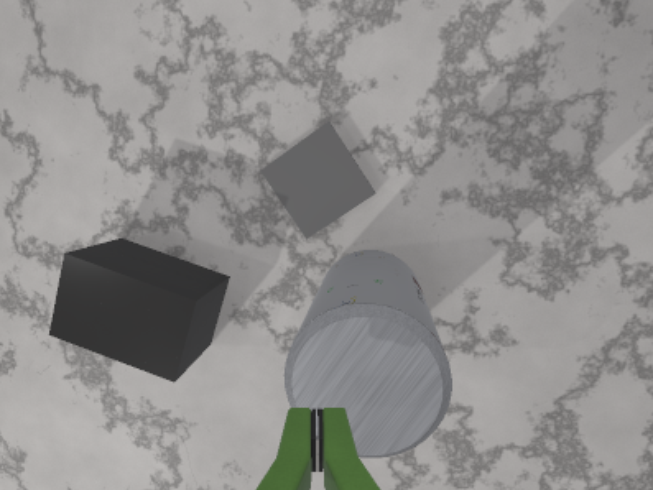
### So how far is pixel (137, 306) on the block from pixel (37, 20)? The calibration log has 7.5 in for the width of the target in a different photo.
roughly 8 in

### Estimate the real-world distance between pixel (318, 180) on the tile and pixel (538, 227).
roughly 5.4 in

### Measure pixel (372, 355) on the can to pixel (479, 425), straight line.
roughly 6.8 in

